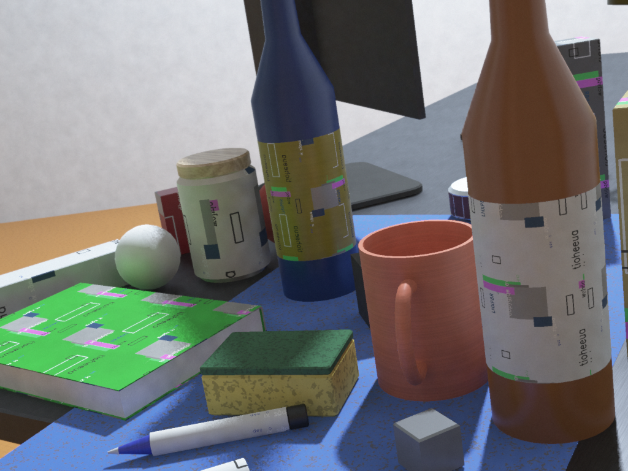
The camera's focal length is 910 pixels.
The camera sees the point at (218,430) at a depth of 59.9 centimeters.
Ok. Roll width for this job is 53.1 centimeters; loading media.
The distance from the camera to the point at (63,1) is 409.6 centimeters.
